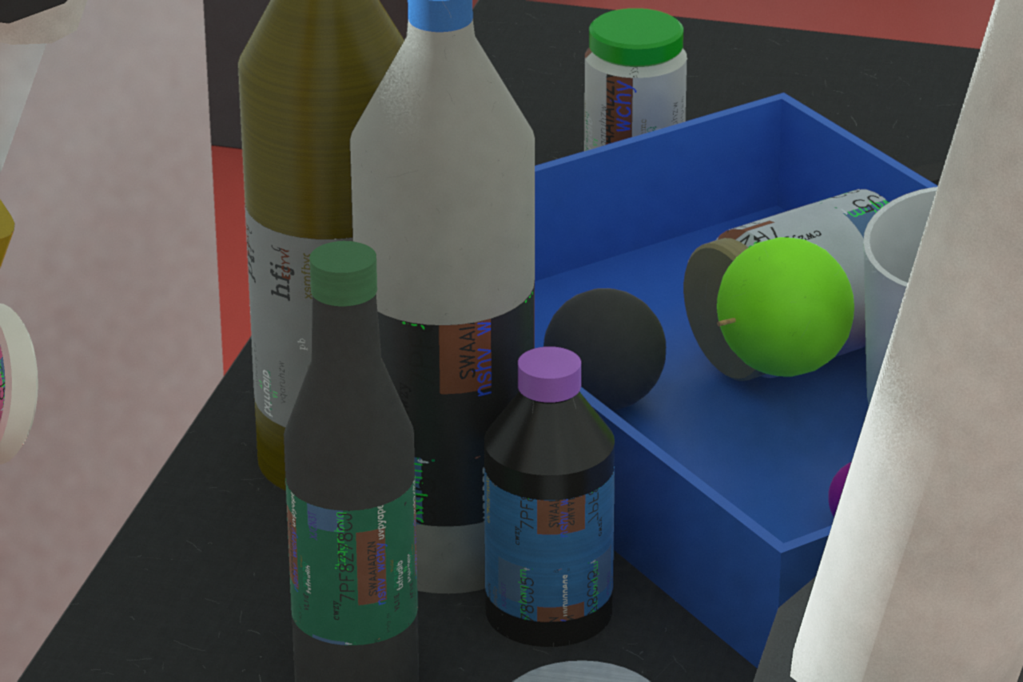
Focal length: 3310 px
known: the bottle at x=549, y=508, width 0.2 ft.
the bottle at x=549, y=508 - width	0.2 ft
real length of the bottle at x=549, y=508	0.5 ft
